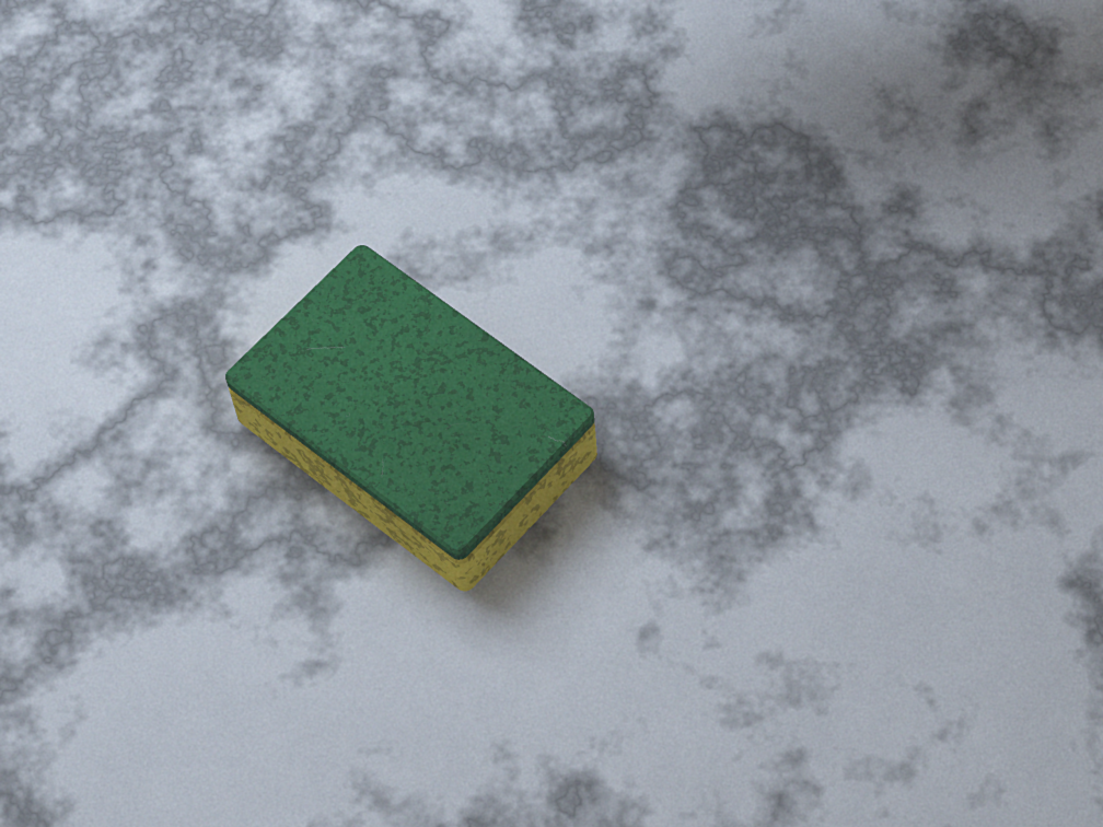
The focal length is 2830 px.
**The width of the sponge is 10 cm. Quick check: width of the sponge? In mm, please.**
100 mm

